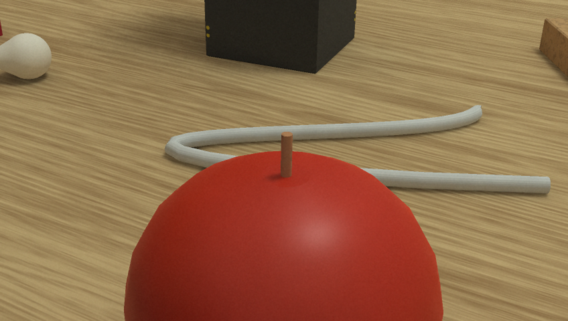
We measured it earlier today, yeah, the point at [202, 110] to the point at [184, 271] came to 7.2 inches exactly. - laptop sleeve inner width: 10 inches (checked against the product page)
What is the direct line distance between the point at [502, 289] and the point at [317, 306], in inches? Straight line: 3.9 inches.
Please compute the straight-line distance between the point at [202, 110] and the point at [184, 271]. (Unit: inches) 7.2 inches, going by the figure you gave.
